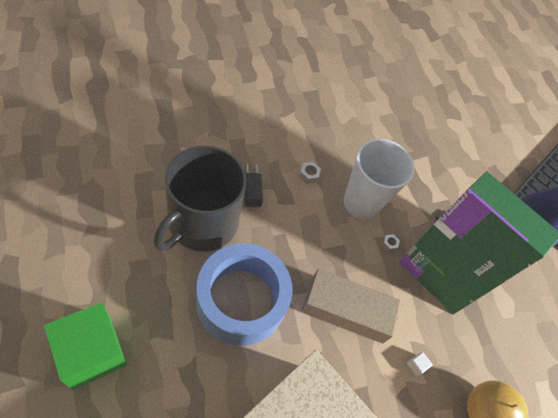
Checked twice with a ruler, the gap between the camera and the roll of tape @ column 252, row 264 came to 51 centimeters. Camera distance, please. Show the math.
Depth = 51.0 cm (as stated)
There's nothing to calculate: the depth is 51.0 cm.
